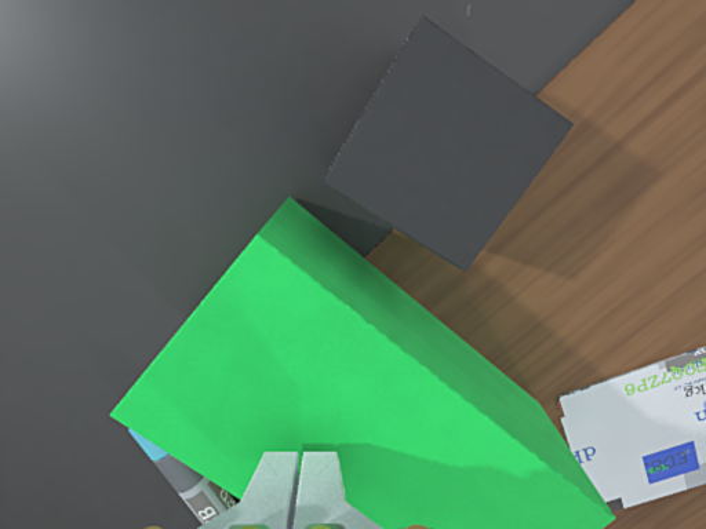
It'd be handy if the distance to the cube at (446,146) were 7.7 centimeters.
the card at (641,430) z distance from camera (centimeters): 15.3
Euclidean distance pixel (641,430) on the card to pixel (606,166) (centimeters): 9.2
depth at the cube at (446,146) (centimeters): 9
